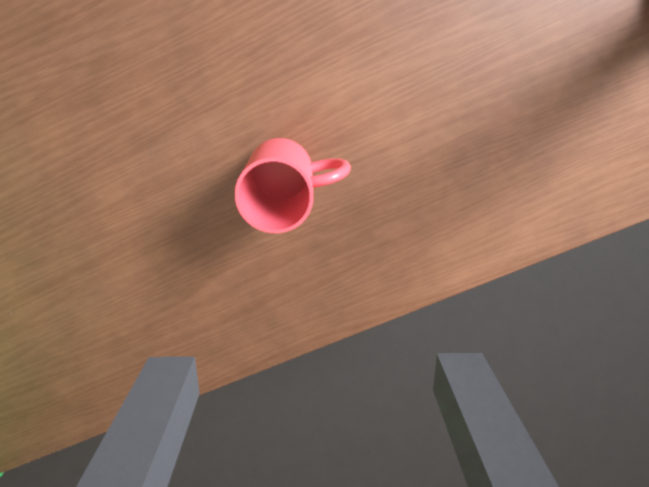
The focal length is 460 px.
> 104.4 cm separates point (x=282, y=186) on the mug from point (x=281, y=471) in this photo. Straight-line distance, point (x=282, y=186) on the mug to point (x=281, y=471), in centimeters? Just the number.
104.4
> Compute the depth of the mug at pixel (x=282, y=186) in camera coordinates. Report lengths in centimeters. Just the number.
39.4
